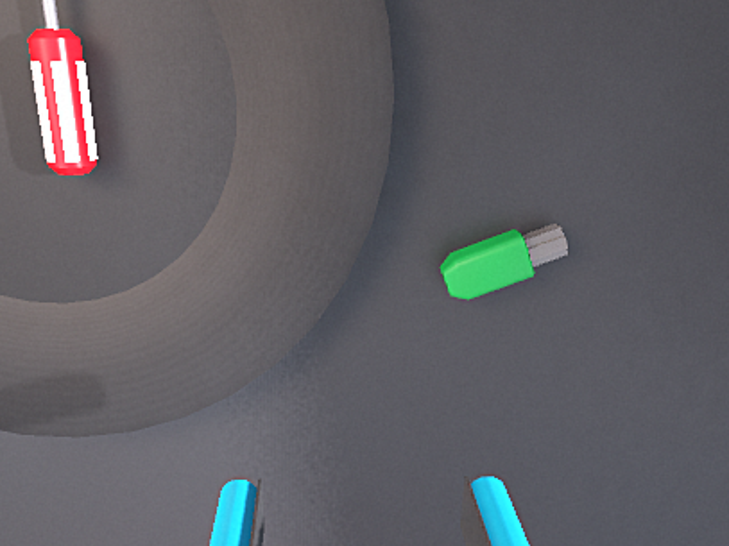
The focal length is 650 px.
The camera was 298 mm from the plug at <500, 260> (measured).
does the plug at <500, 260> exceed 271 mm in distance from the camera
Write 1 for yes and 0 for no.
1

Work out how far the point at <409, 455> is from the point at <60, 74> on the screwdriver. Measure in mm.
Straight line: 243 mm.

